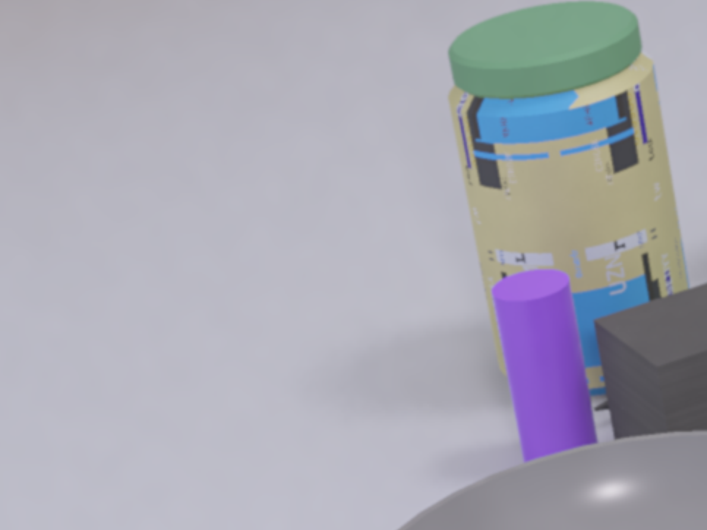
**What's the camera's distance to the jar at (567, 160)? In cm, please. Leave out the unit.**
104.1

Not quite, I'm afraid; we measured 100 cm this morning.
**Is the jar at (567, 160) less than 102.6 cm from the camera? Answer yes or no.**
yes

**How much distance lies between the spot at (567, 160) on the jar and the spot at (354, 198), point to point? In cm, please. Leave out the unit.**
30.8

